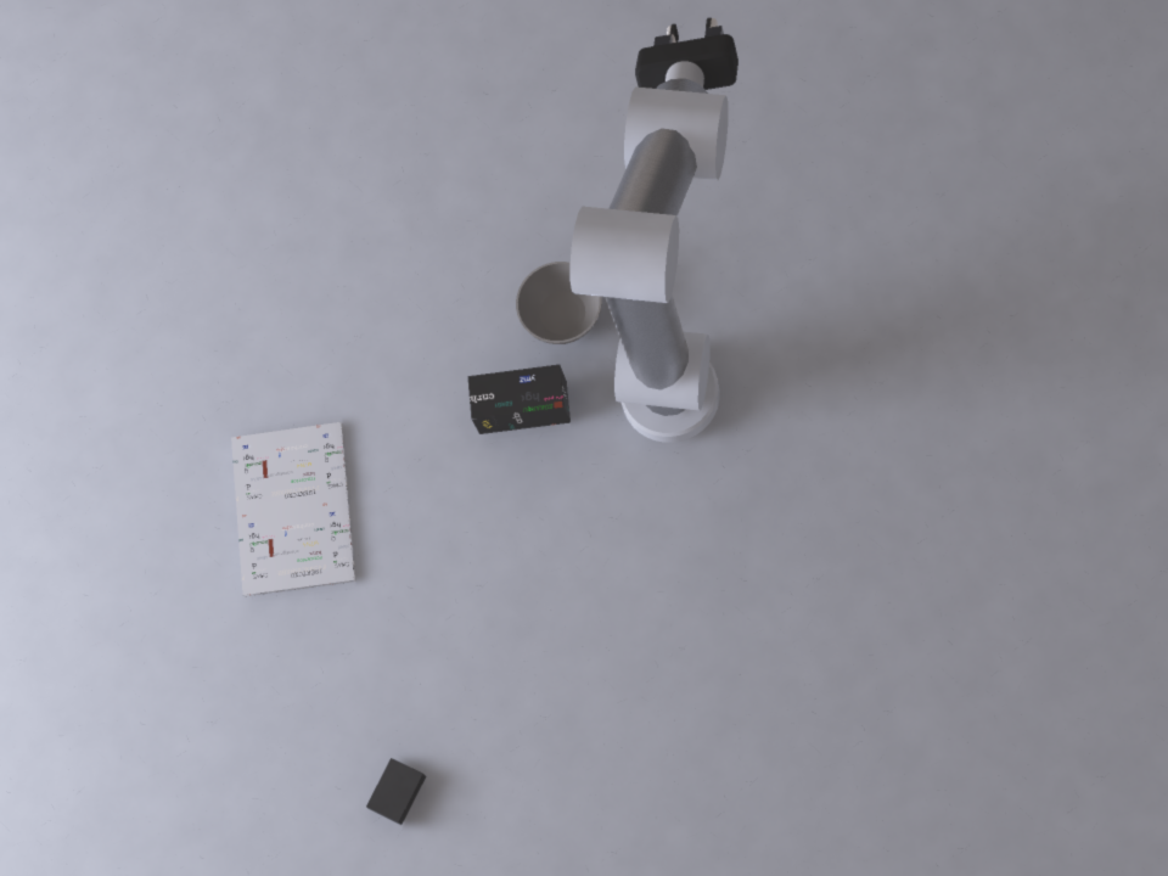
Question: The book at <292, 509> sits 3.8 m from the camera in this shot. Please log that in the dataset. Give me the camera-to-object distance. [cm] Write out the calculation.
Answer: Depth: about 380.0 cm (your figure)
So the depth is 380.0 cm.
